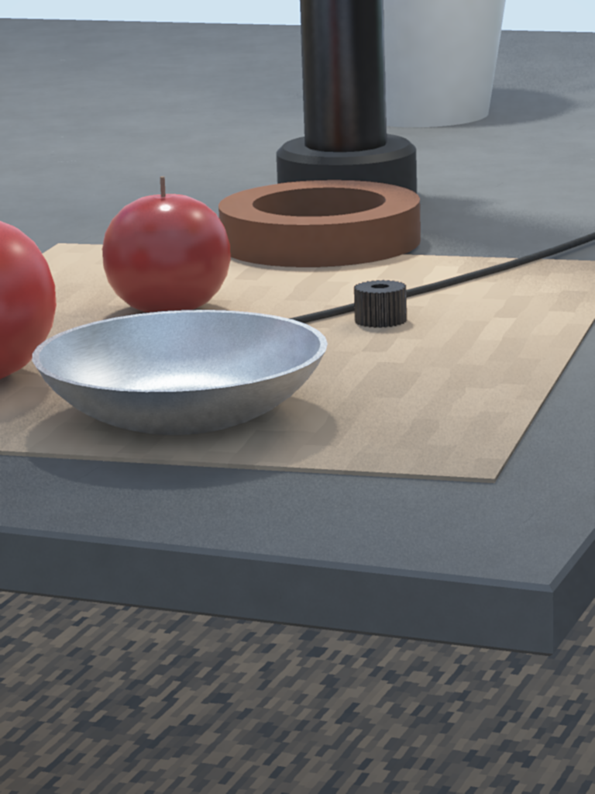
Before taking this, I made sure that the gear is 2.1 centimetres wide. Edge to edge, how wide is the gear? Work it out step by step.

Actual span ≈ 2.1 cm (from the question)
Answer: 2.1 cm
